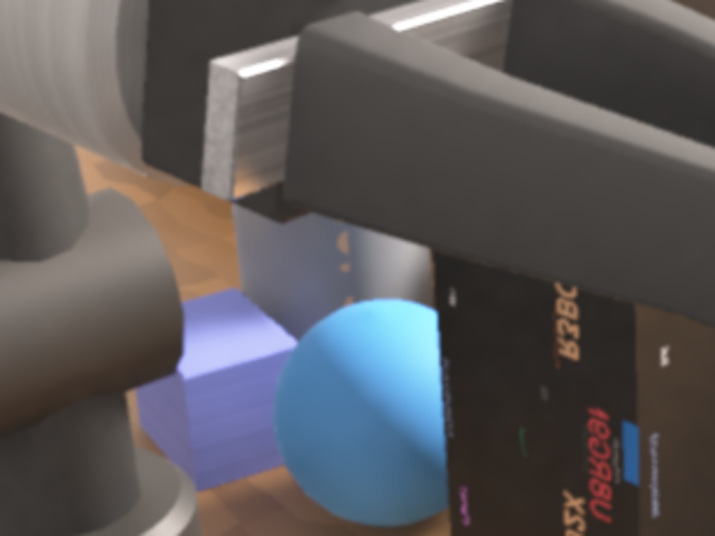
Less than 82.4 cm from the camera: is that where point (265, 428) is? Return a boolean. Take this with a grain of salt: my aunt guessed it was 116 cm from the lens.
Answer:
true
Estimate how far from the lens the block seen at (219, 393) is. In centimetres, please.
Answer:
62.5 cm
